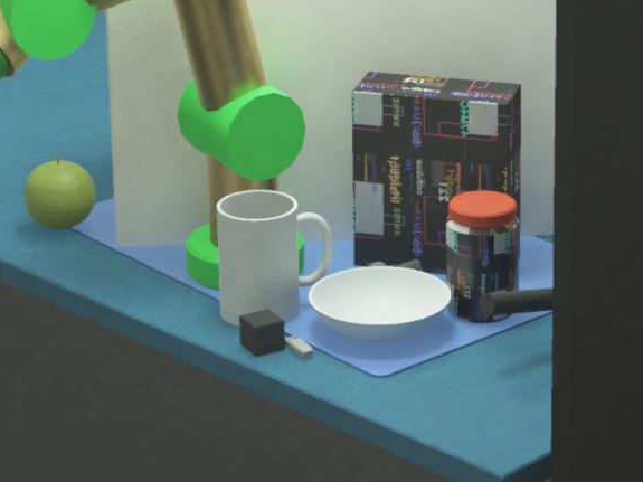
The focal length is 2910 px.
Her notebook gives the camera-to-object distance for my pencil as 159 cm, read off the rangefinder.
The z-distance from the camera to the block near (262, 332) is 279 cm.
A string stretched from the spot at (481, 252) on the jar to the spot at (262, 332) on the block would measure 23 cm.
